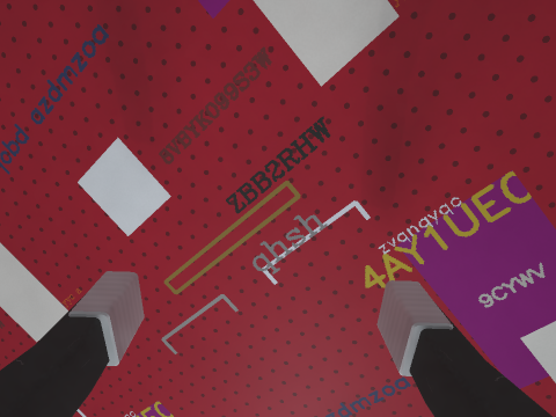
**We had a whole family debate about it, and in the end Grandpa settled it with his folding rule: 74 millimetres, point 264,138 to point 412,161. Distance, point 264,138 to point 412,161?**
It comes to 74 millimetres.

